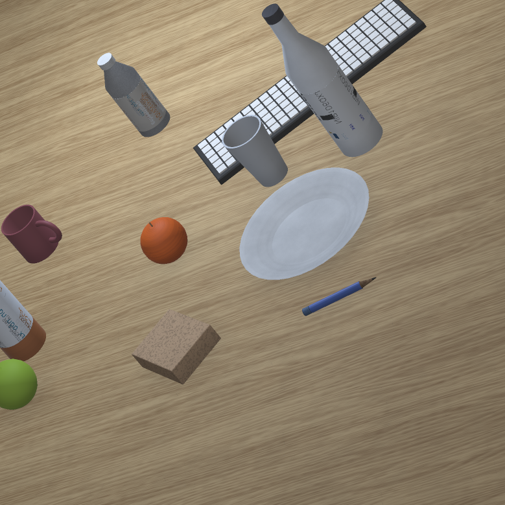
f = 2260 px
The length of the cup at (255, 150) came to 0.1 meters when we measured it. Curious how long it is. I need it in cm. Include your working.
True size ≈ 10.0 cm (from the question)
No estimate is needed, so the answer is 10.0 cm.
